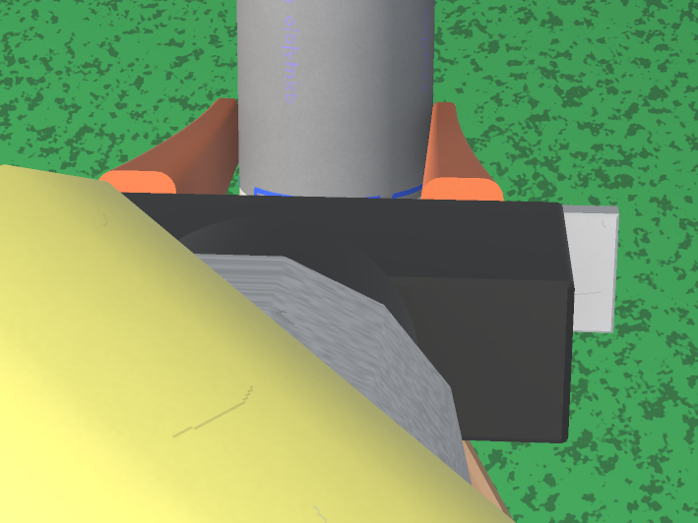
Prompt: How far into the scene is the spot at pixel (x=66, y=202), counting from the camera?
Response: 19.9 cm.

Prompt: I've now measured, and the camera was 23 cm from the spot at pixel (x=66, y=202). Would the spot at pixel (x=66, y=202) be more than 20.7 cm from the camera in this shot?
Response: Yes.

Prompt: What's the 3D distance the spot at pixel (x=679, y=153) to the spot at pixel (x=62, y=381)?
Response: 175 cm.

